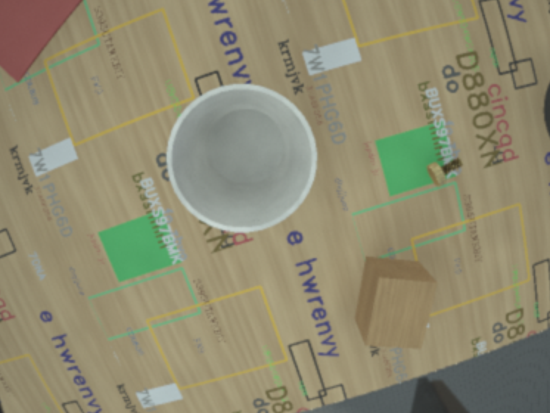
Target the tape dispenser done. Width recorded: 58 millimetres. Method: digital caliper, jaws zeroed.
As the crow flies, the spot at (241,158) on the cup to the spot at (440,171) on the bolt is 153 millimetres.
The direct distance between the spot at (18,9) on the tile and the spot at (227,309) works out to 307 millimetres.
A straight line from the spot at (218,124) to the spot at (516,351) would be 1463 millimetres long.
